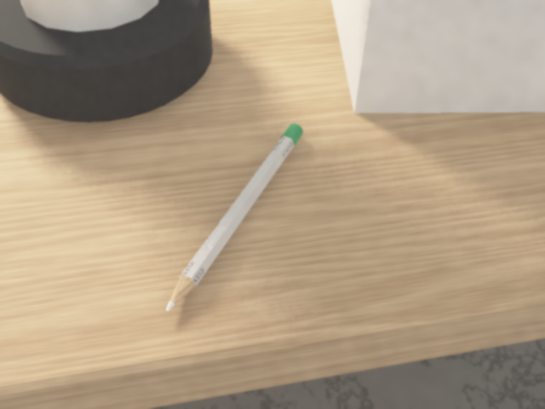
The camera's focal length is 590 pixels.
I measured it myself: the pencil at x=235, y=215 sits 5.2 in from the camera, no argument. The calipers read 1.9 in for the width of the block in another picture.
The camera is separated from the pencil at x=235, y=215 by 5.2 in.
